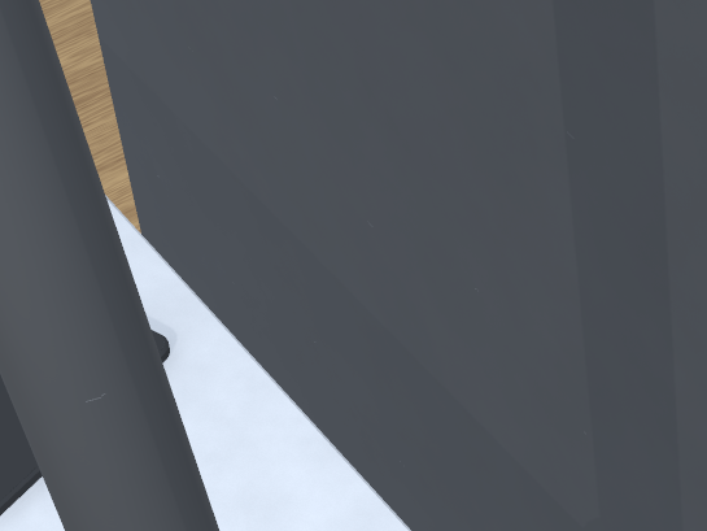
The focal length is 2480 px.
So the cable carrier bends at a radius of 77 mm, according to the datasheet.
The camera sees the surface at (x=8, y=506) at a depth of 1256 mm.
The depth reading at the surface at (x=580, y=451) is 1271 mm.
